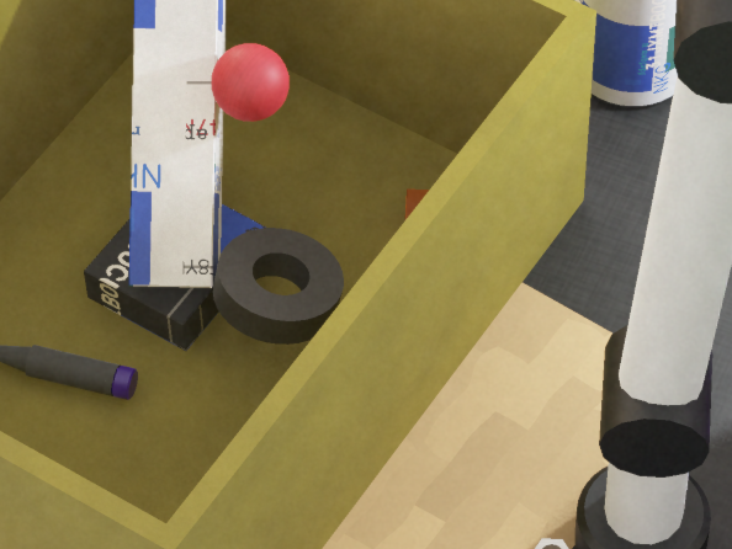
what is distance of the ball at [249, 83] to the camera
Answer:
1.63 m
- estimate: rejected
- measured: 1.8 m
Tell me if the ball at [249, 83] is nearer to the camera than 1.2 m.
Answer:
No
